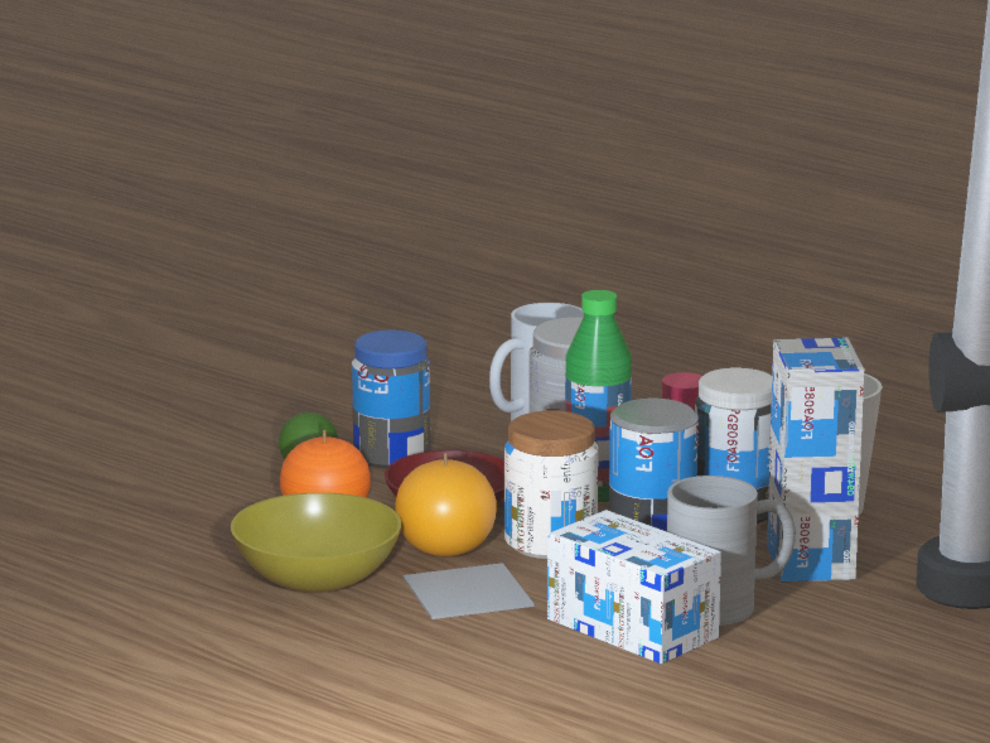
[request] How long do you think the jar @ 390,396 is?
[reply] approx. 0.12 meters
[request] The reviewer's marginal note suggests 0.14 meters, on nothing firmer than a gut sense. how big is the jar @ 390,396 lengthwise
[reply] approx. 0.12 meters
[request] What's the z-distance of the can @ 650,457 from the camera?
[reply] approx. 2.9 meters
